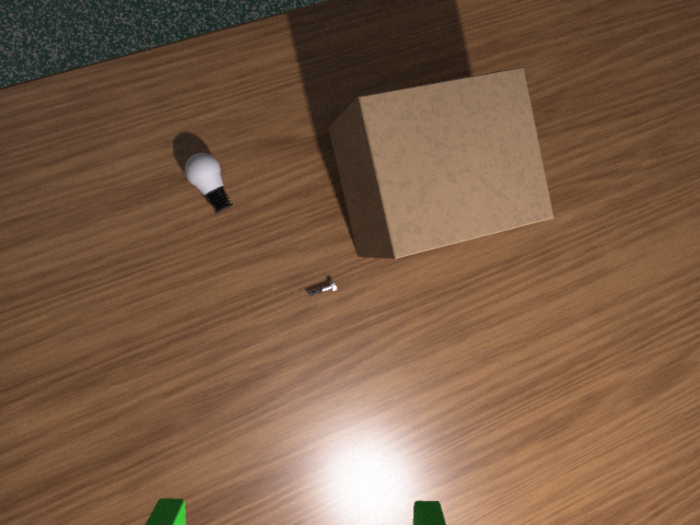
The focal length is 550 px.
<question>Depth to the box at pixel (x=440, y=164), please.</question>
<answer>0.323 m</answer>
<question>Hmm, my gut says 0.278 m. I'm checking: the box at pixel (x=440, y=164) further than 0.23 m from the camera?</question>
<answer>yes</answer>
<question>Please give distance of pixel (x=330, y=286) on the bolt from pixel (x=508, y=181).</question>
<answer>0.139 m</answer>
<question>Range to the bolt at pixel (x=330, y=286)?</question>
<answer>0.389 m</answer>
